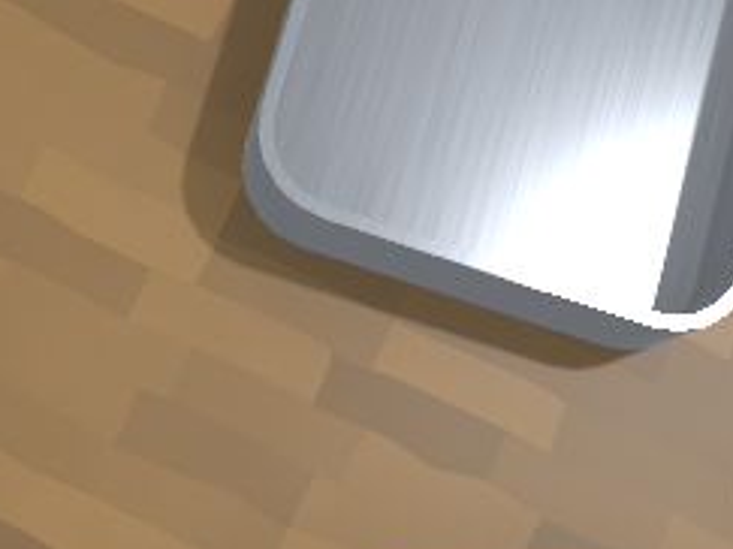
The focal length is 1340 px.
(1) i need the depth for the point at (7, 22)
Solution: ~26.3 centimetres
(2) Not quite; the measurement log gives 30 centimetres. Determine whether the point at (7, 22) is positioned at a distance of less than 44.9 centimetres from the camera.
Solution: Yes
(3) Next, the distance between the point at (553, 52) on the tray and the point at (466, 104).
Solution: ~2.5 centimetres
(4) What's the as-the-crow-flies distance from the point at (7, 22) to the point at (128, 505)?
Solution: ~11.2 centimetres
